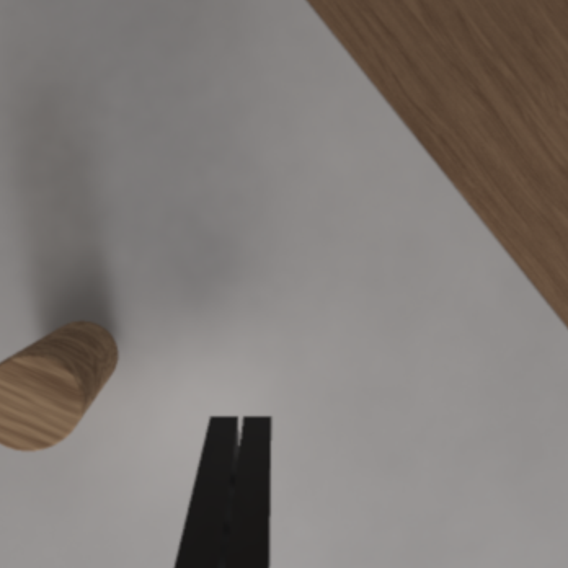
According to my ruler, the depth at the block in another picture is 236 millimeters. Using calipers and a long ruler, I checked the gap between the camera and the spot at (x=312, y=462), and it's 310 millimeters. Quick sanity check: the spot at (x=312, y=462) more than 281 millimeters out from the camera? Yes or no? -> Yes.
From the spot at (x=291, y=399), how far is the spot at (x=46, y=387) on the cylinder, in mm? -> About 157 millimeters.
